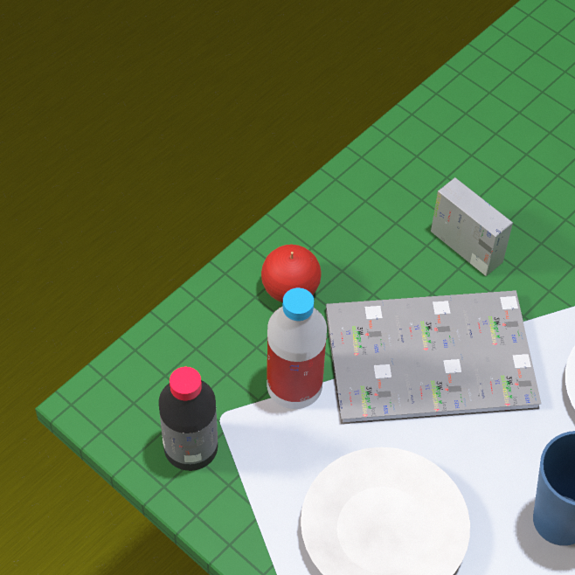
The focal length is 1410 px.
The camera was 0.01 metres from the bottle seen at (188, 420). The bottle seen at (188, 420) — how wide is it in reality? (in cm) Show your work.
0.01 metres can't be right, so I'll go by the picture.
Depth ~ 137.6 cm
Edges: (161, 420), (216, 416)
Size in the image = sqrt((216 - 161)**2 + (420 - 416)**2) = 55 px
Real size = depth * size in the image / focal length = 137.6 * 55 / 1410 = 5.4 cm
